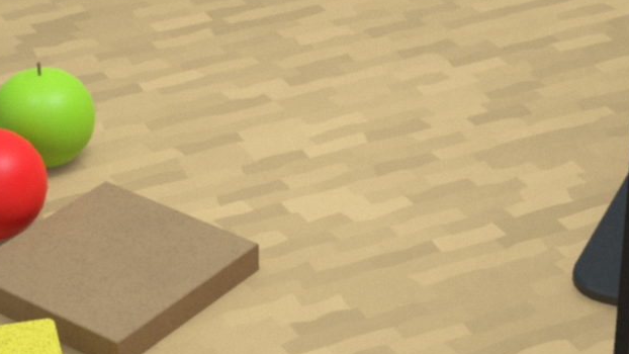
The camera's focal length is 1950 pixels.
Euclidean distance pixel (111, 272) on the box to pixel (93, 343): 0.064m.
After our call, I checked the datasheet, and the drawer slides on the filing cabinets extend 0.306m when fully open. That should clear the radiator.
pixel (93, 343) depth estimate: 1.181m.
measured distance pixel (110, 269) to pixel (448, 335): 0.217m.
